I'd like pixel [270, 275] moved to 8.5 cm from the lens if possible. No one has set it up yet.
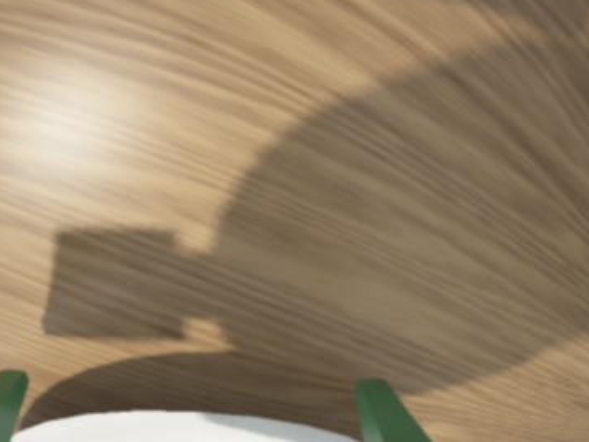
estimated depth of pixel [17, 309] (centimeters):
8.5
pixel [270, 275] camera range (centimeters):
9.1
